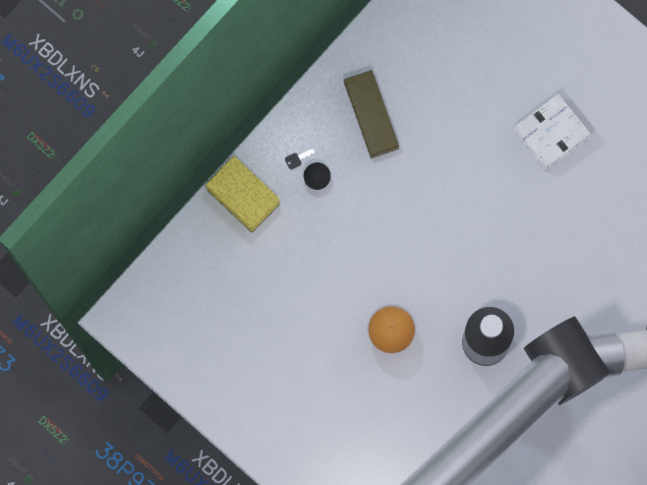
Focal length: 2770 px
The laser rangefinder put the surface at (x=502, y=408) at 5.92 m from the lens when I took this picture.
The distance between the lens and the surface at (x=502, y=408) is 5.92 m.
